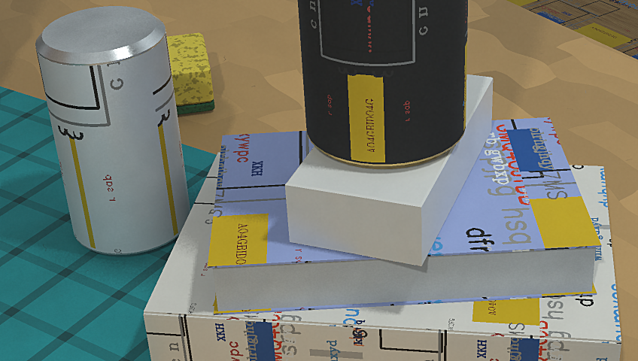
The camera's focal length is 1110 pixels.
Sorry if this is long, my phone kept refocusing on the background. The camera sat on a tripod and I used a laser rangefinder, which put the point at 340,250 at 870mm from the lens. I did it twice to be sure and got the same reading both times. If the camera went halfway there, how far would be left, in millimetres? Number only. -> 435
